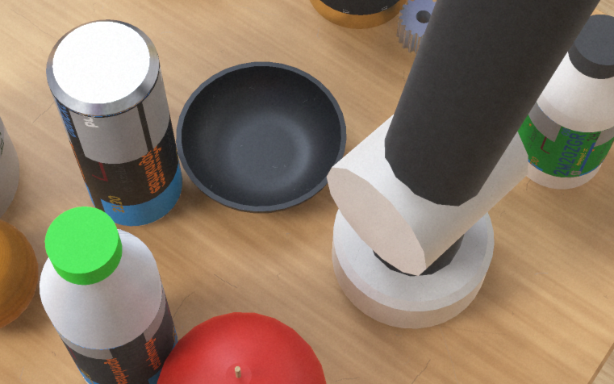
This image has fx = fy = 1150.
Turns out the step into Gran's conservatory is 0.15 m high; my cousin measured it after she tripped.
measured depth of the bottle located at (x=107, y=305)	0.49 m
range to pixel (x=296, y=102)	0.67 m
